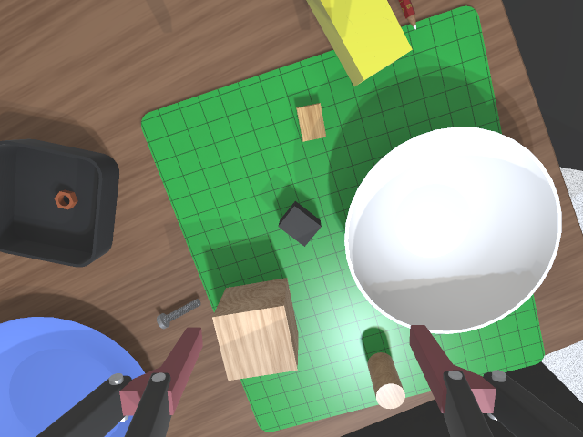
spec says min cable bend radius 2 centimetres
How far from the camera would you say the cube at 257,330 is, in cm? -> The depth of the cube at 257,330 is 35 centimetres.
